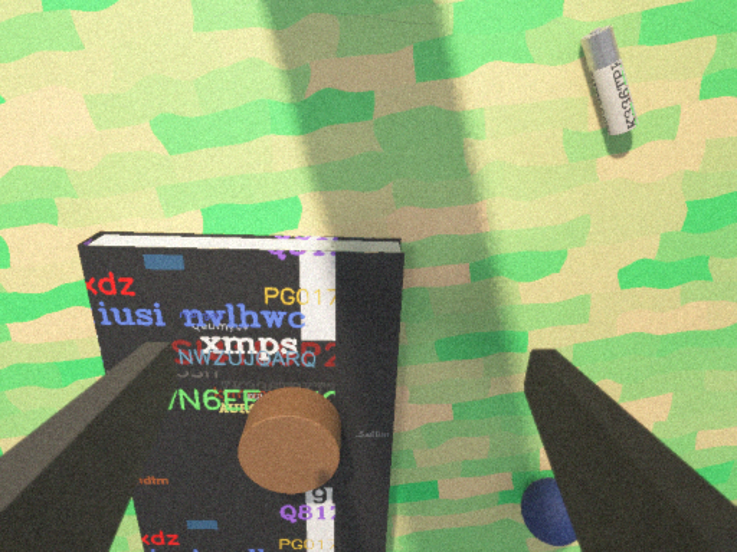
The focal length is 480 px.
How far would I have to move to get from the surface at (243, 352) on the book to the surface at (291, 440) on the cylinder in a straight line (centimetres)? 5.6 cm
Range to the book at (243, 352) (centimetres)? 27.3 cm
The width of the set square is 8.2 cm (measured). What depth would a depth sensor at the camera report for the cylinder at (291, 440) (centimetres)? 26.5 cm
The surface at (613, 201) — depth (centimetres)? 26.8 cm
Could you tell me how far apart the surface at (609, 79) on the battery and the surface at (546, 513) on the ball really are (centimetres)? 26.5 cm
